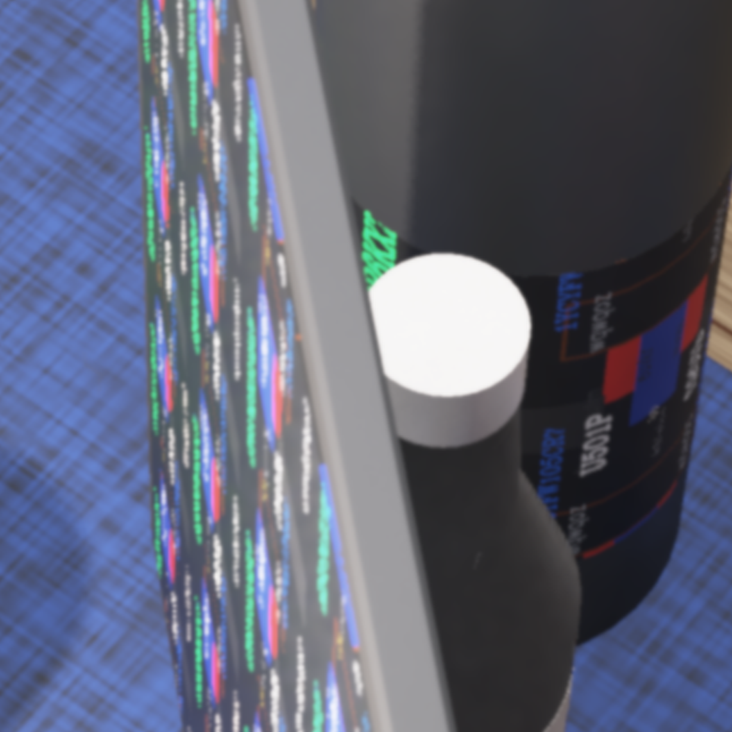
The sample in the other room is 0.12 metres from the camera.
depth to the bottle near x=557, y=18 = 0.84 metres
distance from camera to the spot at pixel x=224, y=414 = 0.66 metres
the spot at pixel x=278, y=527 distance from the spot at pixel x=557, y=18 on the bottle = 0.27 metres
